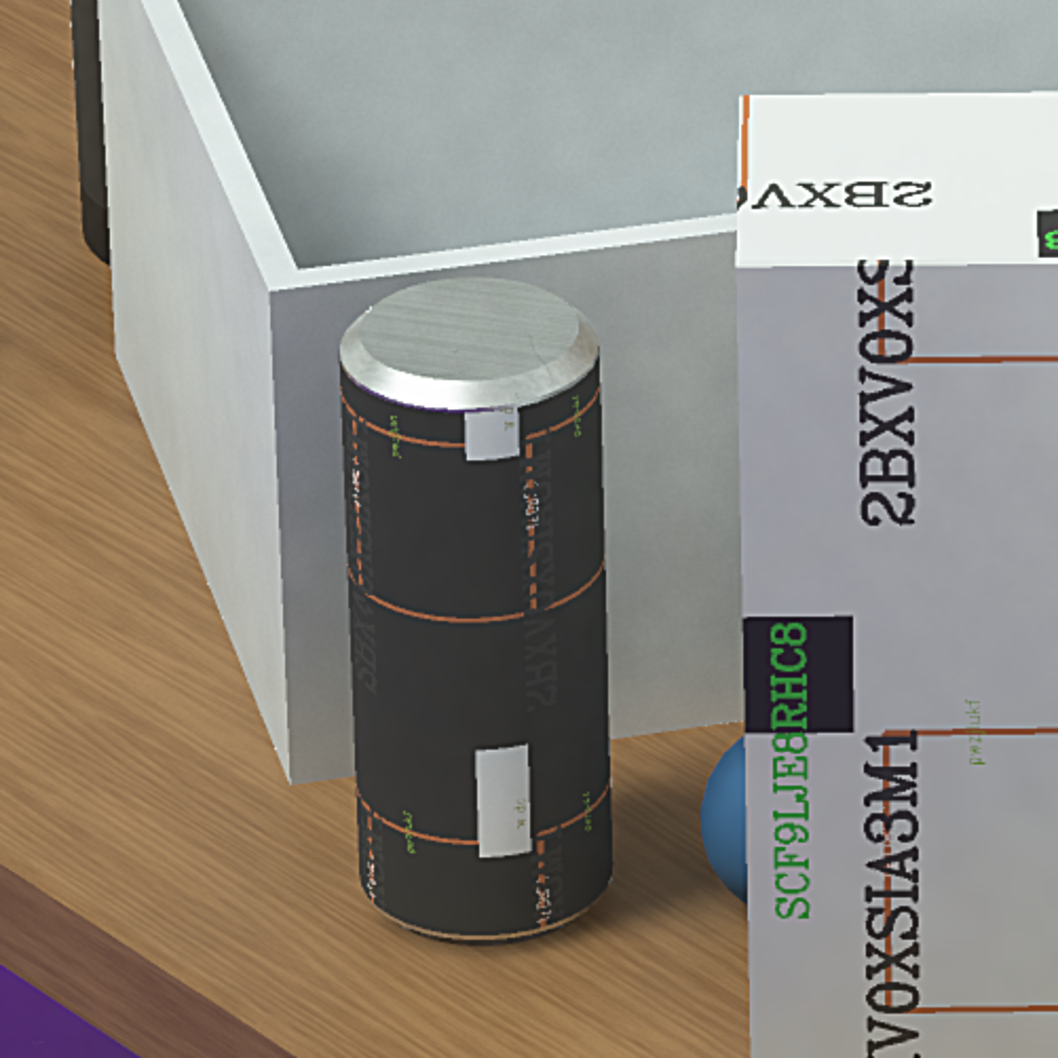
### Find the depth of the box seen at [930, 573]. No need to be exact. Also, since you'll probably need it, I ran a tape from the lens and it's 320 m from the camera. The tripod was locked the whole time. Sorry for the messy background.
Roughly 1.9 m. The 320 m figure must have the wrong number or unit.

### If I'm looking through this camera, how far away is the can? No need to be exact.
2 m

